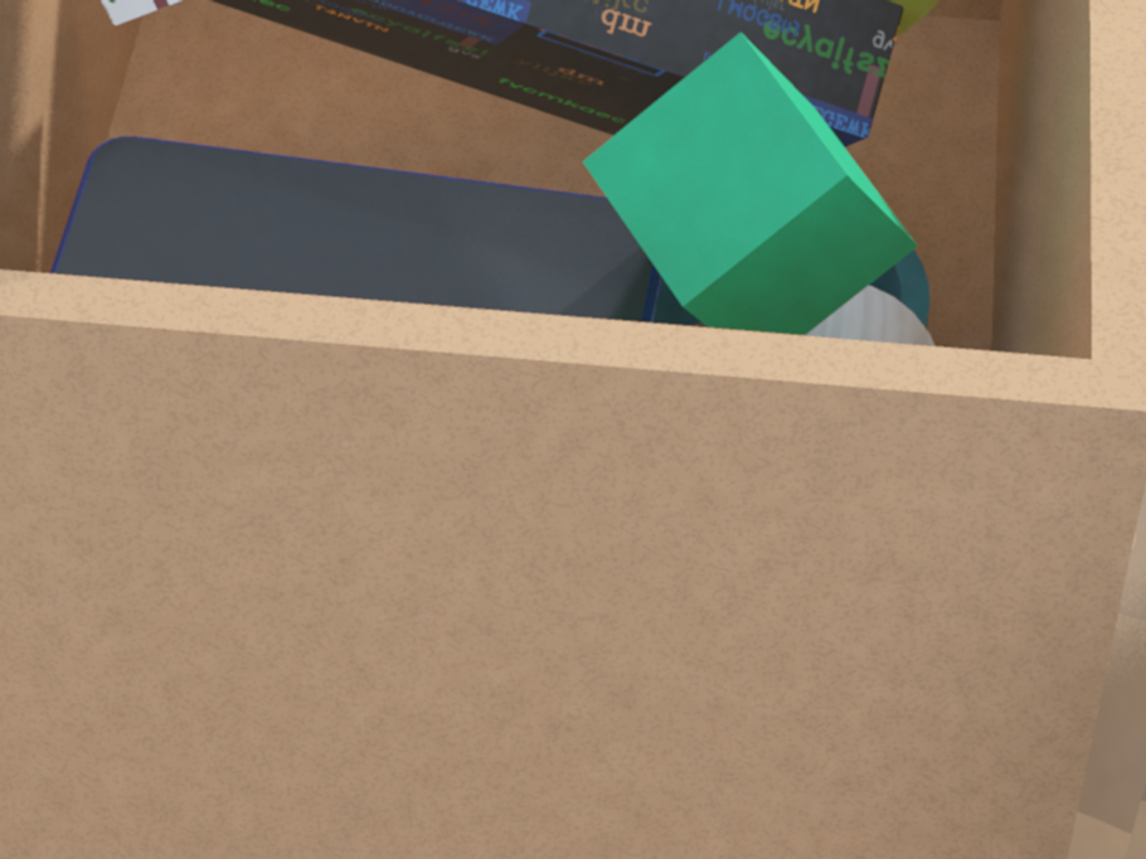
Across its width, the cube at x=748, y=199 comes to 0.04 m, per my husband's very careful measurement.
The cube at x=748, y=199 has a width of 0.04 m.
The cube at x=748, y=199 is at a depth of 0.59 m.
